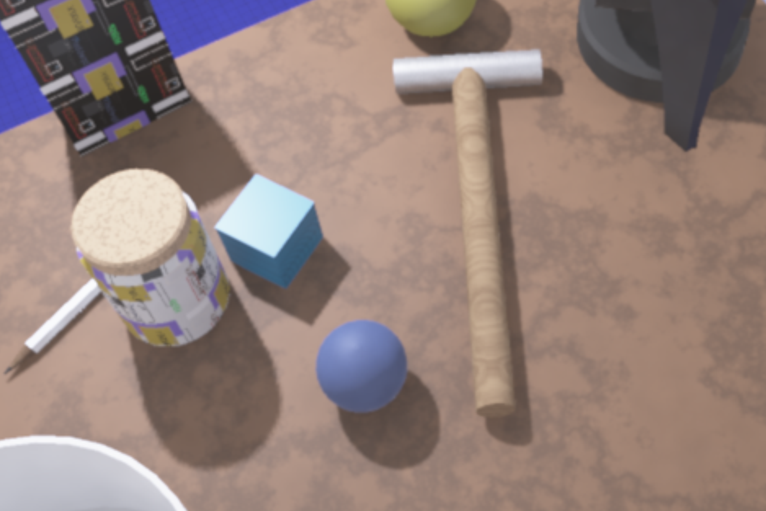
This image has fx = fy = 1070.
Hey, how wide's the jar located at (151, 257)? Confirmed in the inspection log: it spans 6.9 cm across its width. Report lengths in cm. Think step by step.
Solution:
True size = 6.9 cm (from the question)
Answer: 6.9 cm
